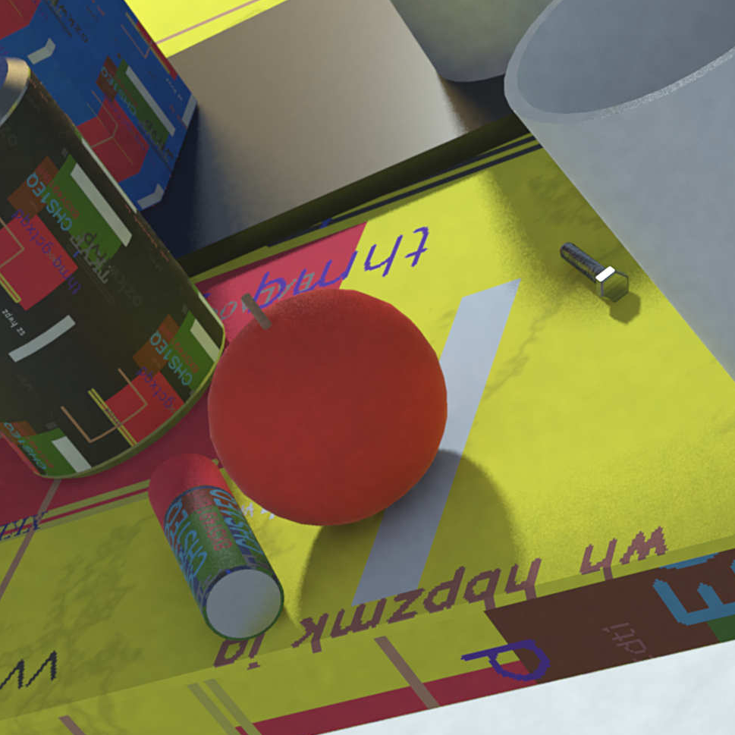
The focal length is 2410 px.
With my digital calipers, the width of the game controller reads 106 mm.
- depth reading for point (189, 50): 928 mm.
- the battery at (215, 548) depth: 603 mm.
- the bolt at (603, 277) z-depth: 625 mm.
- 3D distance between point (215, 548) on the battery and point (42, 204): 129 mm.
